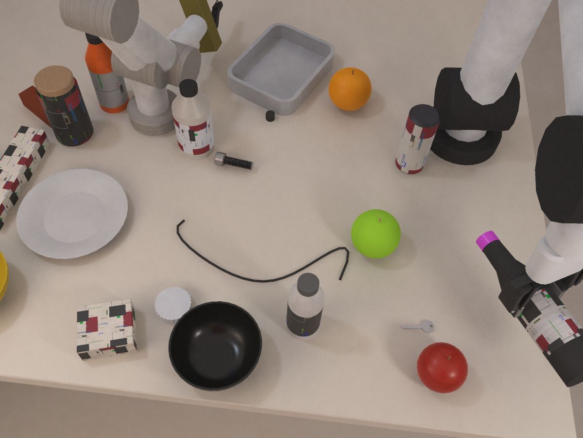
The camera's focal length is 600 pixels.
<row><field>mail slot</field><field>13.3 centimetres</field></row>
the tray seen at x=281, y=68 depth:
122.9 centimetres
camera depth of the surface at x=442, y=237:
102.4 centimetres
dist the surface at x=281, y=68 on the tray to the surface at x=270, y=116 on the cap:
14.3 centimetres
